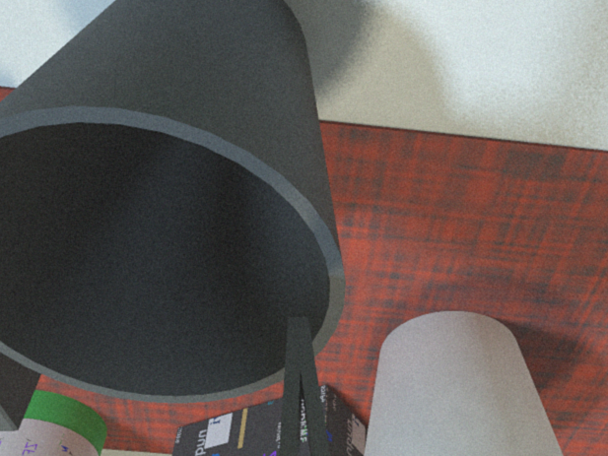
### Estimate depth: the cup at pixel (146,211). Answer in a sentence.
Along the camera's viewing axis, the cup at pixel (146,211) is 19.4cm out.

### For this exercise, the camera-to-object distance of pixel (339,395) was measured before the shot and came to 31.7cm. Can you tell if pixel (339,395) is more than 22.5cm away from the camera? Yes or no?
Yes.

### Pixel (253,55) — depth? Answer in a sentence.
Measured from the camera, pixel (253,55) is 14.4cm away.

